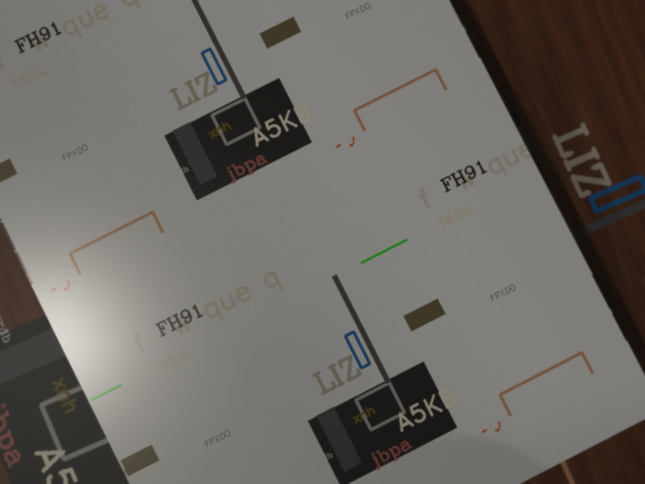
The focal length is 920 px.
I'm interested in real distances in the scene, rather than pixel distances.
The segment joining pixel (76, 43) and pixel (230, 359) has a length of 11.3cm.
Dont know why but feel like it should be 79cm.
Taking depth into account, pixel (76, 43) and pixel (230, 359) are 11.3cm apart.
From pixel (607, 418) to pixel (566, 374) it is 1.9cm.
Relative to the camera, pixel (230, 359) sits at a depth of 29.2cm.
